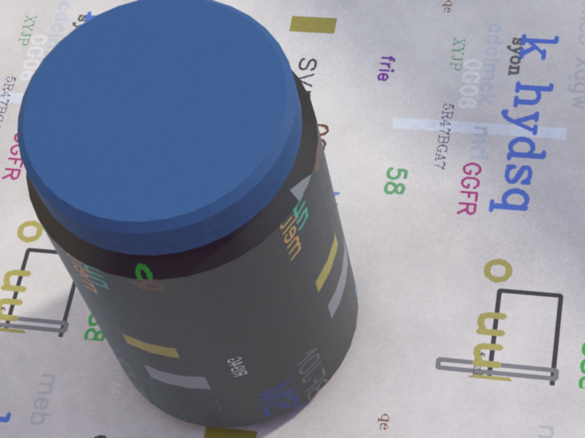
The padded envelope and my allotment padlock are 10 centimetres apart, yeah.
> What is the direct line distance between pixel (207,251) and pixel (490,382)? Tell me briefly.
Estimated: 12.3 centimetres.
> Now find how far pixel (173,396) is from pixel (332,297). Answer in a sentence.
My estimate is 5.5 centimetres.
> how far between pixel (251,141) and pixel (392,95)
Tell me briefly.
Just about 15.5 centimetres.
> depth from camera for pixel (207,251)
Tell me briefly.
38.7 centimetres or so.
